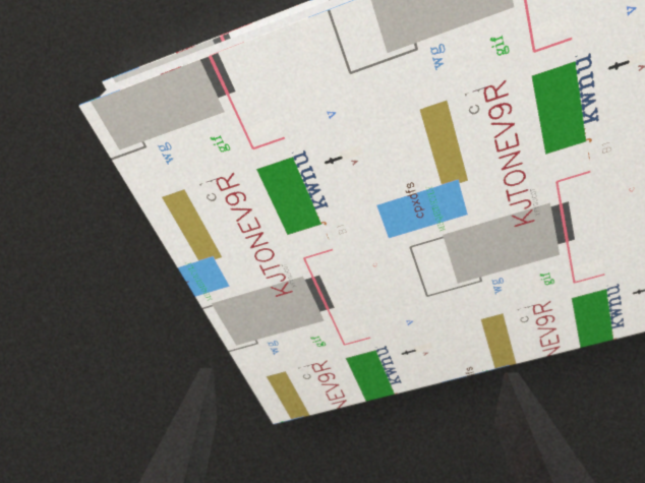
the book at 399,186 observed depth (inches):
6.5
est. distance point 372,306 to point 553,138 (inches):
2.8
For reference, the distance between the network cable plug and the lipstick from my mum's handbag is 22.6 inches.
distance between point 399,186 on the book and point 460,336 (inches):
2.3
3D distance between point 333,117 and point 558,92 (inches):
2.2
